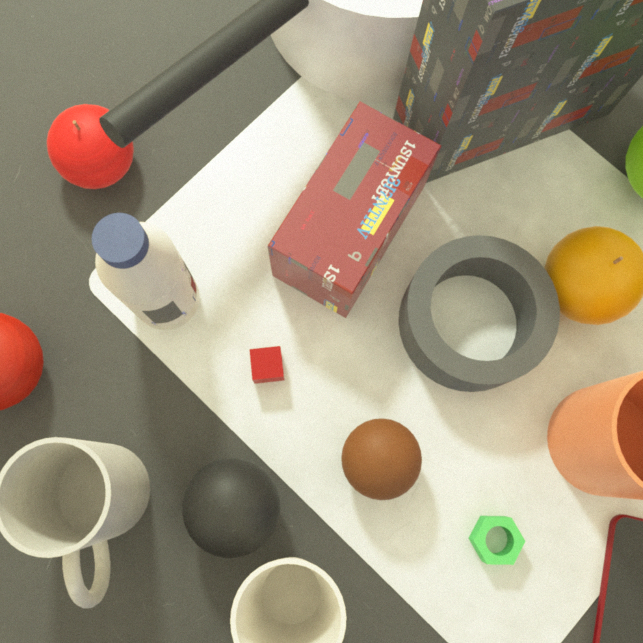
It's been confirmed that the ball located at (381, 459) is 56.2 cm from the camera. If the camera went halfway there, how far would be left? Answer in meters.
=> 0.281
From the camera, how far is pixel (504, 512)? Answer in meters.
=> 0.623
